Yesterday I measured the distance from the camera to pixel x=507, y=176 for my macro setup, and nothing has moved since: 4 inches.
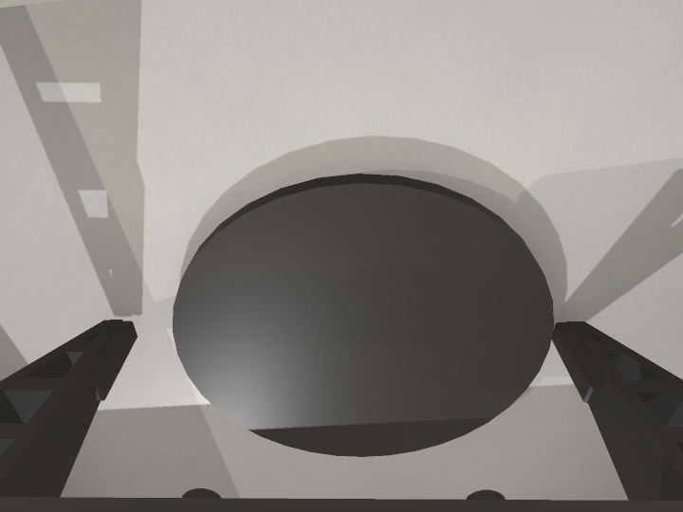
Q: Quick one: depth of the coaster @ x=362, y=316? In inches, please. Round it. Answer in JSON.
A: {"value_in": 5}
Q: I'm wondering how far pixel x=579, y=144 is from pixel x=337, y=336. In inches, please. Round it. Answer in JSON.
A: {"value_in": 3}
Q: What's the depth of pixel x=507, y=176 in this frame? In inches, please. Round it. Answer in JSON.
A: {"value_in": 4}
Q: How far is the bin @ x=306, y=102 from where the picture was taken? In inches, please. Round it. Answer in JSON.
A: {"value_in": 4}
